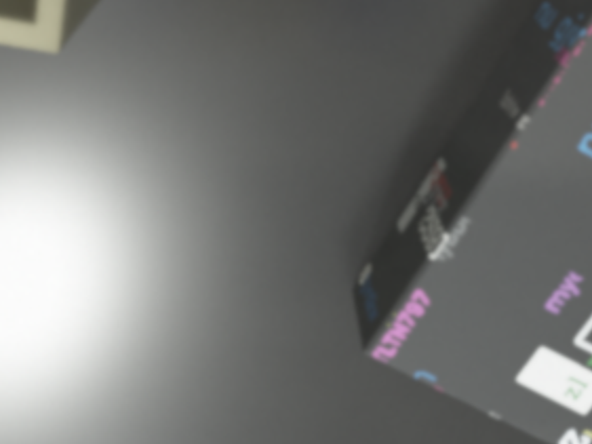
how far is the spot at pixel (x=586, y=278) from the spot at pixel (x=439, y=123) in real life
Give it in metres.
0.043
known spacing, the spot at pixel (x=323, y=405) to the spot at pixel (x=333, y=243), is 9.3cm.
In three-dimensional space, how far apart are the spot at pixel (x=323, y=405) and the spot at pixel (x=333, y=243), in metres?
0.093
